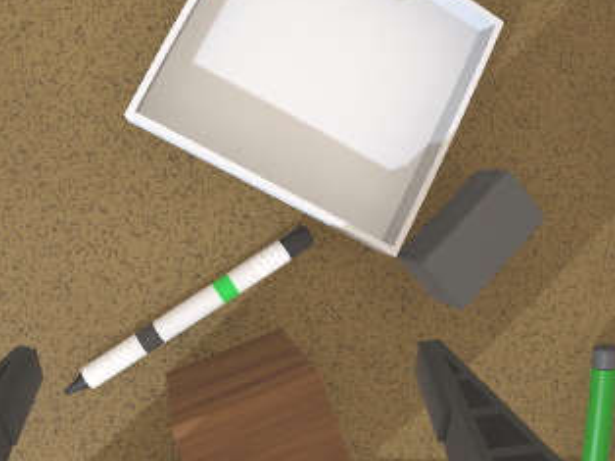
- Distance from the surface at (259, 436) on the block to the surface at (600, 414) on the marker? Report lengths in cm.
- 19.6cm
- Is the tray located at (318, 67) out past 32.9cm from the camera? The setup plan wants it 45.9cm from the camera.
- no
